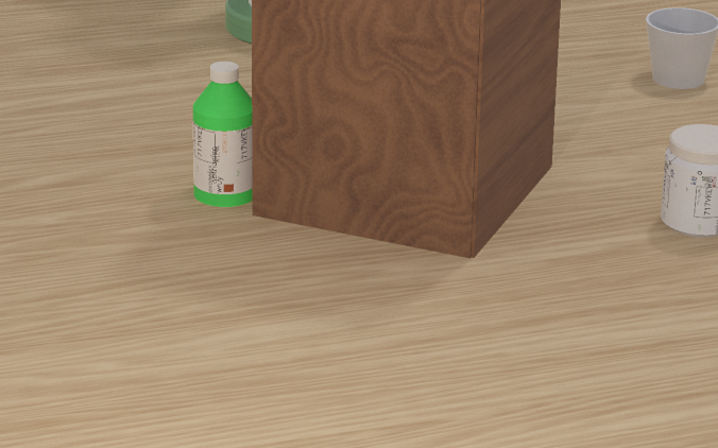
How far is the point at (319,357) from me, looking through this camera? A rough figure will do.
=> around 230 cm
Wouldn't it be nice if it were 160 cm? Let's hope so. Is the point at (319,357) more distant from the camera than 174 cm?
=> yes
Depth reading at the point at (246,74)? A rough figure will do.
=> around 293 cm
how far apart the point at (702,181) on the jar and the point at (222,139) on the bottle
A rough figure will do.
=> around 51 cm
